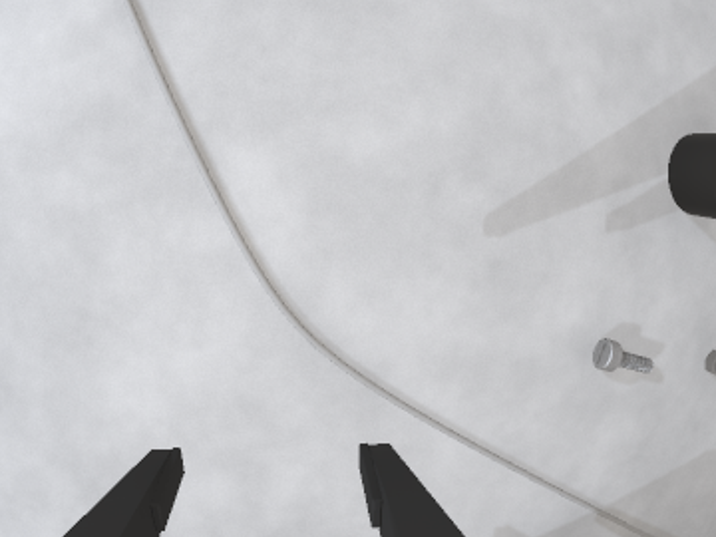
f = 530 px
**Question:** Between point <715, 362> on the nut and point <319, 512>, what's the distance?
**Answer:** about 23.4 cm

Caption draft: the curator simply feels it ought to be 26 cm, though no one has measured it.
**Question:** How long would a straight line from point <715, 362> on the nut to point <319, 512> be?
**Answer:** about 23.4 cm

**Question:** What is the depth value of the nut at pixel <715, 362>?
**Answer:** about 25.2 cm

